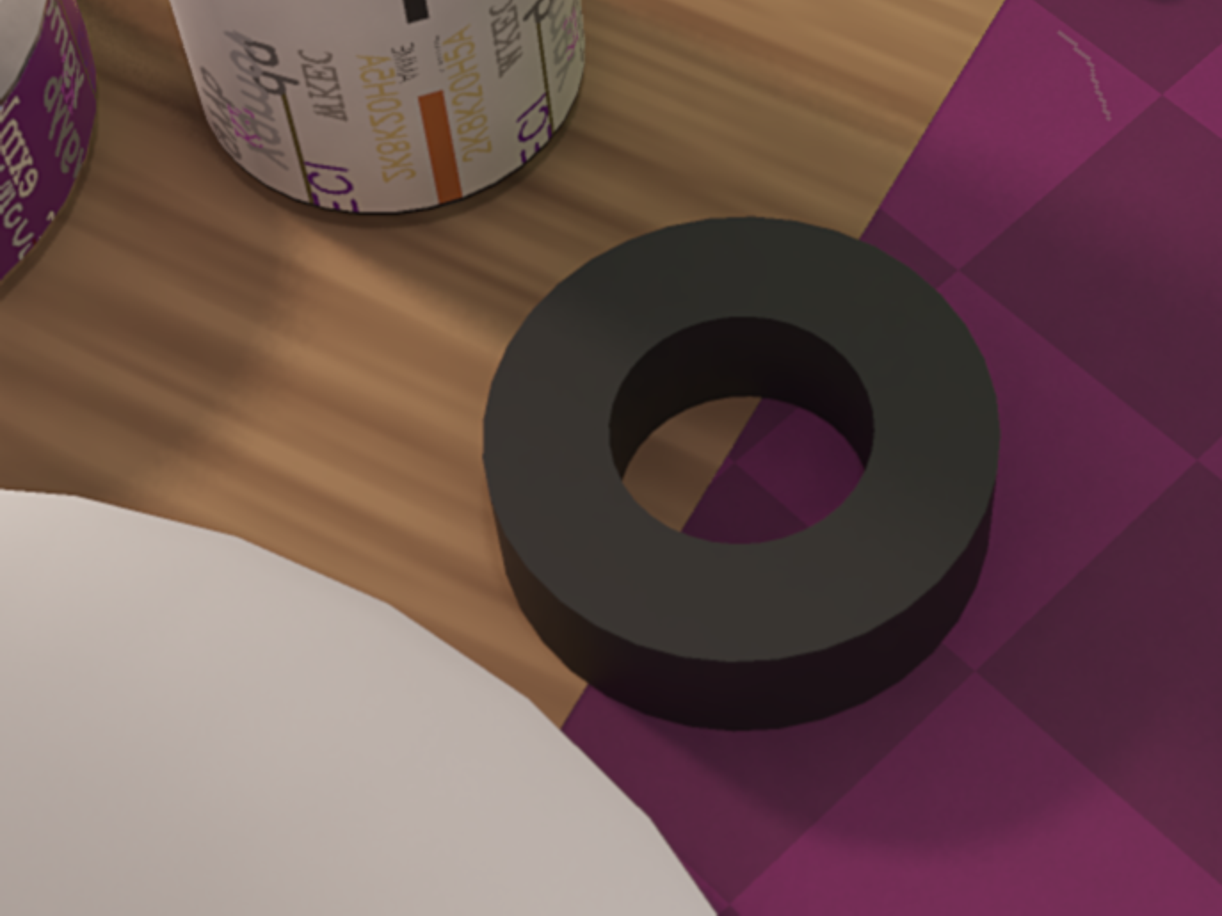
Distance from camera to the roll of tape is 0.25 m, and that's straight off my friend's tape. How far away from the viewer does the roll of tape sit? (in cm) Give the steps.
Distance = 25.0 cm (your figure)
There's nothing to calculate: the depth is 25.0 cm.
